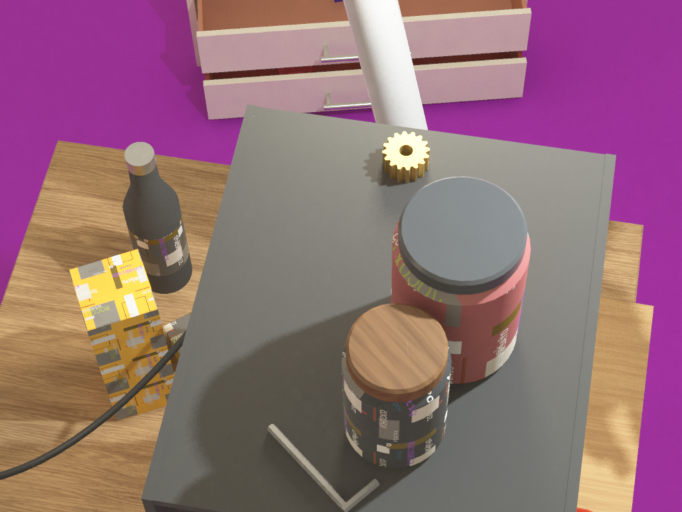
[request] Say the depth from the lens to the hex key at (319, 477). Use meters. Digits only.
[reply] 0.969
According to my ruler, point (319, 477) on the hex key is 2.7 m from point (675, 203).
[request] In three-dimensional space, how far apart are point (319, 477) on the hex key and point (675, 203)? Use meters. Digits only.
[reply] 2.7
